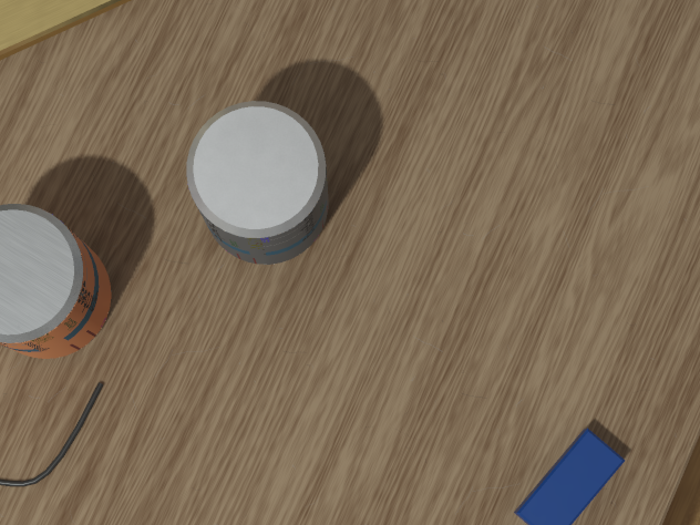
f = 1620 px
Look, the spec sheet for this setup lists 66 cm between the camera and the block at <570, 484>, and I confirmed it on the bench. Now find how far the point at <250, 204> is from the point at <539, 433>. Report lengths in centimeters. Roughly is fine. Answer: 16 cm
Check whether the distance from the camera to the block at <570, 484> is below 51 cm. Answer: nope
